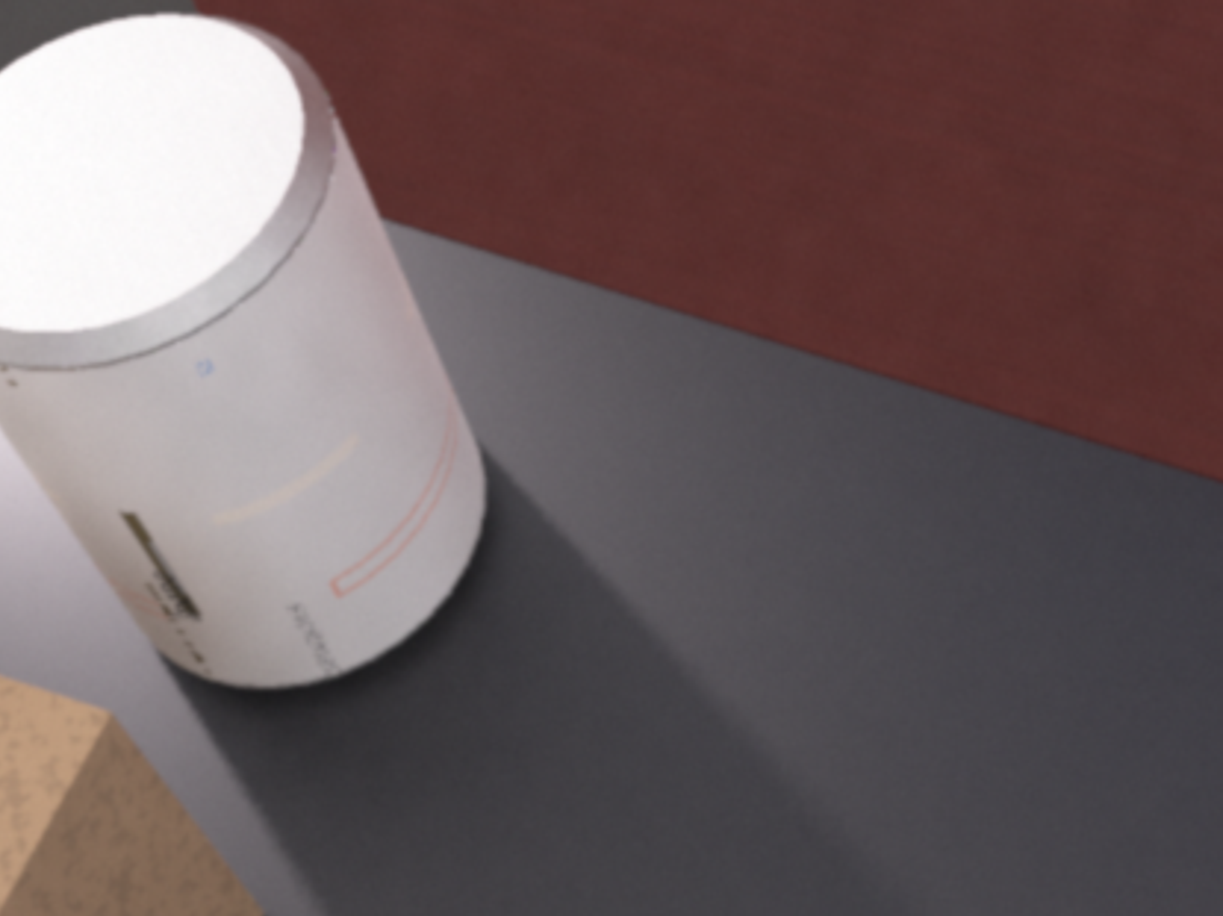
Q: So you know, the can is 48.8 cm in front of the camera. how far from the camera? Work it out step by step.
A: Distance from the camera = 48.8 cm (as stated)
No estimate is needed, so the answer is 48.8 cm.
